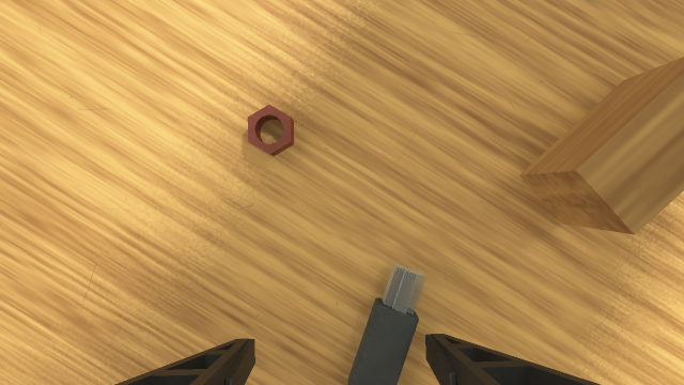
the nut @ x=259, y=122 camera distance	13.8 cm
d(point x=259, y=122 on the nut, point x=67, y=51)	8.2 cm
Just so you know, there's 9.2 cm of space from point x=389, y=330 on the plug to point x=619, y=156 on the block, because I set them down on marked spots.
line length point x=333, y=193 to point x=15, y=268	12.9 cm
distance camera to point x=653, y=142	10.8 cm
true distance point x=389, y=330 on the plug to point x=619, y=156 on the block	9.2 cm
